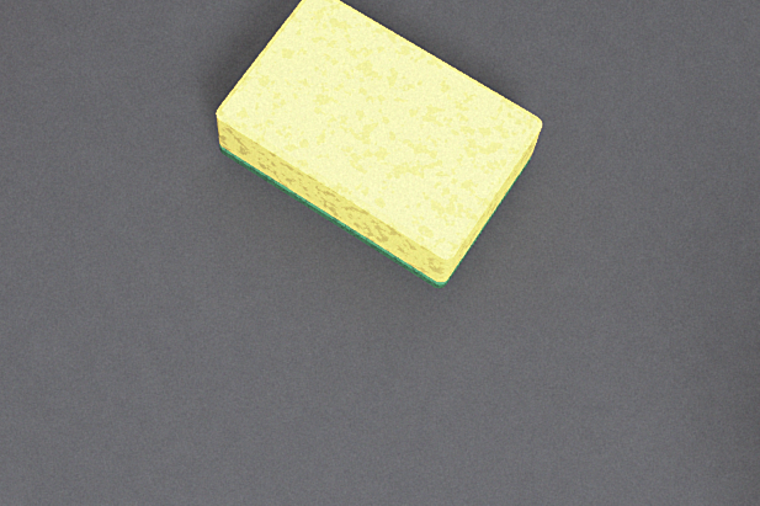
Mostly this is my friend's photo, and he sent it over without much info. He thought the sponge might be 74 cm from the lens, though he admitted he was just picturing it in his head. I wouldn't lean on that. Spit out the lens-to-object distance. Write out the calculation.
Actual size ≈ 10.3 cm
Edges: (258, 59), (497, 209)
Apparent size = √((497 - 258)² + (209 - 59)²) = 282 px
Focal length ≈ 1580 px
Depth = focal length · actual size / apparent size = 1580 · 10.3 / 282 = 57.7 cm
